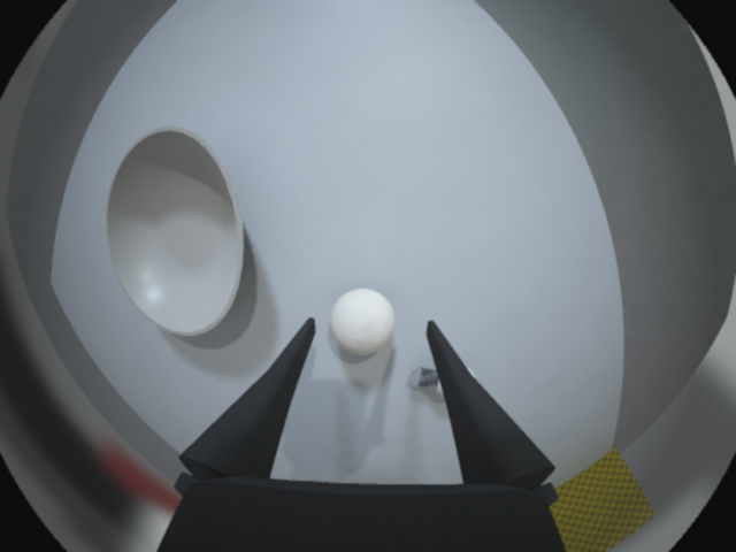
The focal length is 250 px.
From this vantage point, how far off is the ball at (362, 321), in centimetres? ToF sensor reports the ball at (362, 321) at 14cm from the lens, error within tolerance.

The stated value is 14cm.

